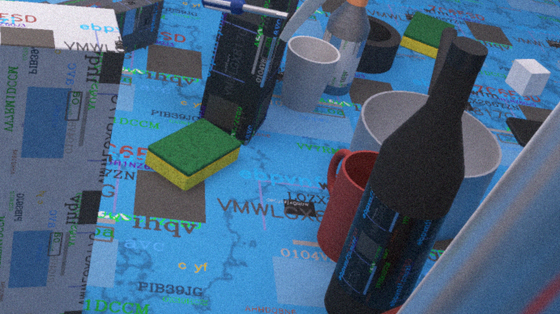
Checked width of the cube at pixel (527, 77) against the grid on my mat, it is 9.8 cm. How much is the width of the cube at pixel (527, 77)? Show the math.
Physical span ~ 9.8 cm, as given
So the width is 9.8 cm.
